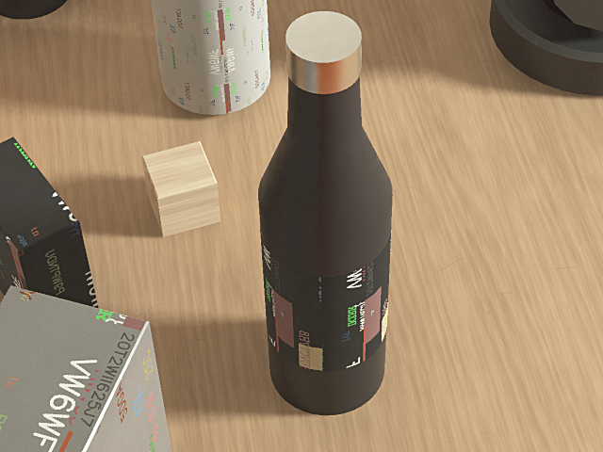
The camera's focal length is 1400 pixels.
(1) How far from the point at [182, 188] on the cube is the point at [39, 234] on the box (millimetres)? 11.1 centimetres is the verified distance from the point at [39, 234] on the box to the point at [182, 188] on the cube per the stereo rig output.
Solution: 111 mm
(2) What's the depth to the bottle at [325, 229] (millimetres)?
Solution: 602 mm
